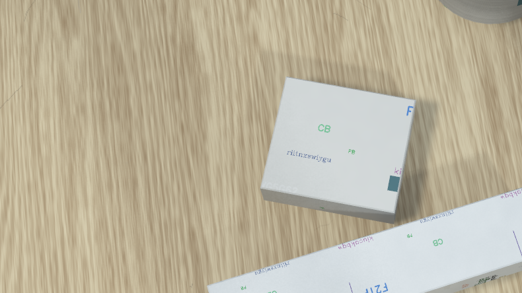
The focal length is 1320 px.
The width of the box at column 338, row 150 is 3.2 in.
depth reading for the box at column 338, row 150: 30.9 in.
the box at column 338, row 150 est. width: 3.2 in.
